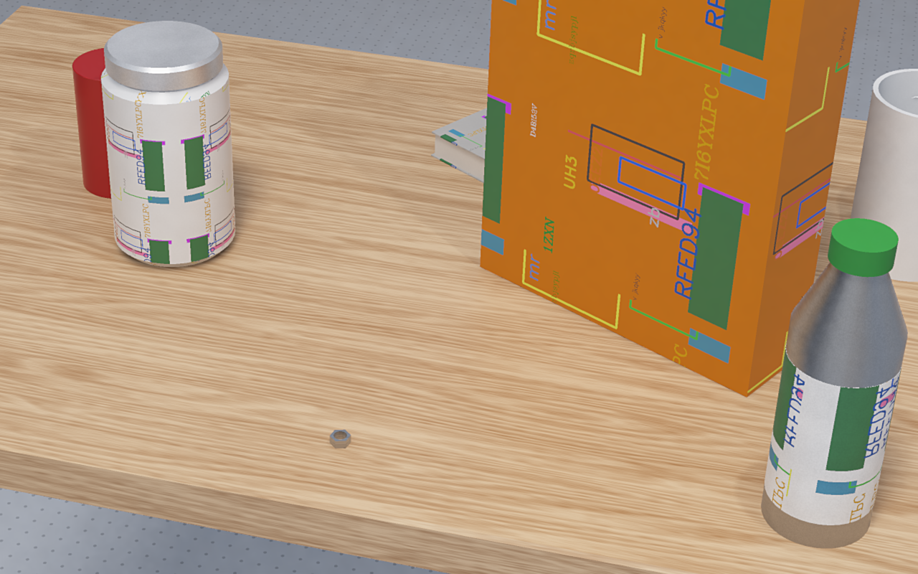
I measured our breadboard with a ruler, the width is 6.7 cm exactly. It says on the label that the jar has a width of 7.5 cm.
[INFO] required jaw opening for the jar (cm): 7.5
